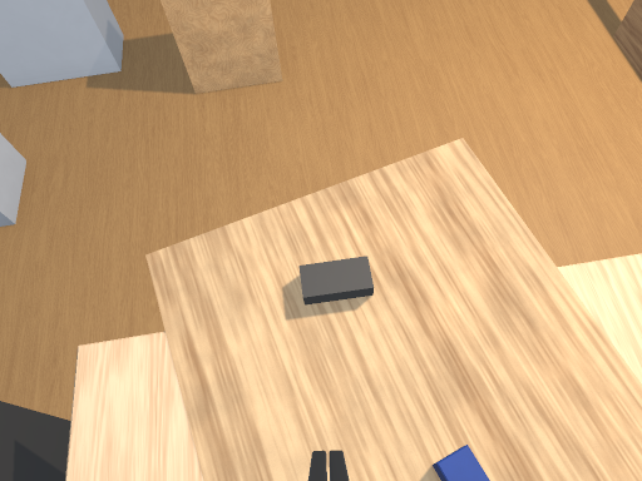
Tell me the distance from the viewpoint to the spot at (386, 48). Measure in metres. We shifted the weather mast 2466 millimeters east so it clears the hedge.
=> 1.862
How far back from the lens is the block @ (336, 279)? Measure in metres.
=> 0.452
